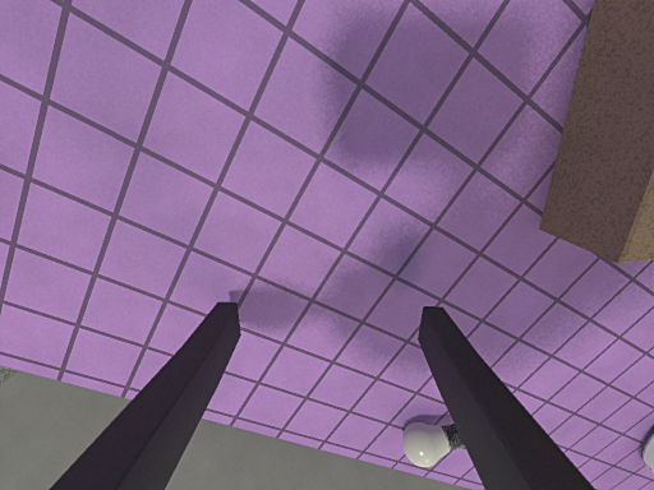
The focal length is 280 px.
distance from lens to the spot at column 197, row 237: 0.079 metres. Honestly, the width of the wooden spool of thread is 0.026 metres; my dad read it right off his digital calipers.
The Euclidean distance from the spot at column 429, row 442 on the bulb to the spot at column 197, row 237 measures 0.112 metres.
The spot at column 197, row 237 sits 0.079 metres from the camera.
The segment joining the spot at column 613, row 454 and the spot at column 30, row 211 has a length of 0.265 metres.
